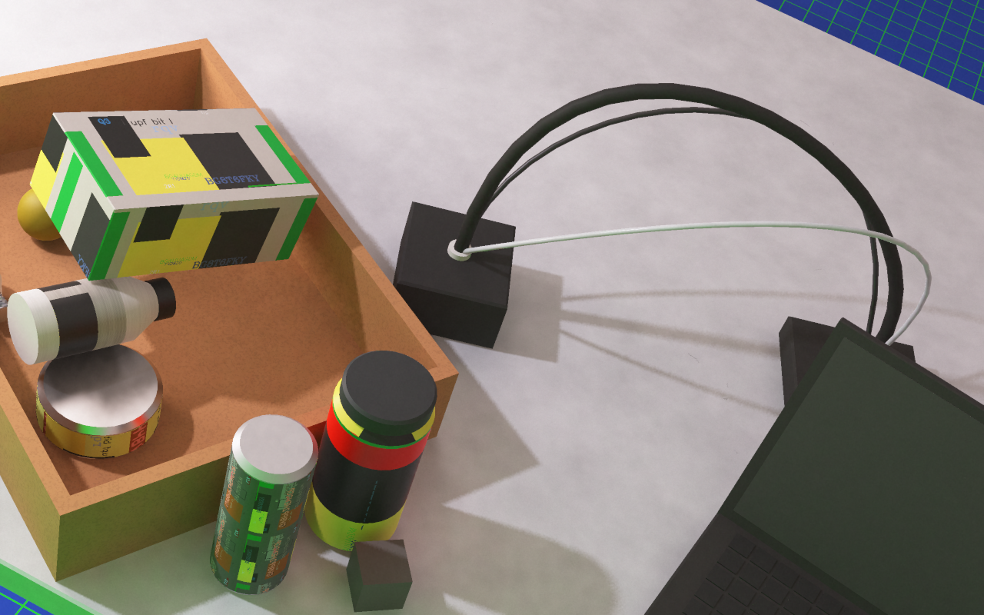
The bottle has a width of 4.9 centimetres.
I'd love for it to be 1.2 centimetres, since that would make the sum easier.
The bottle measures 4.9 centimetres across.
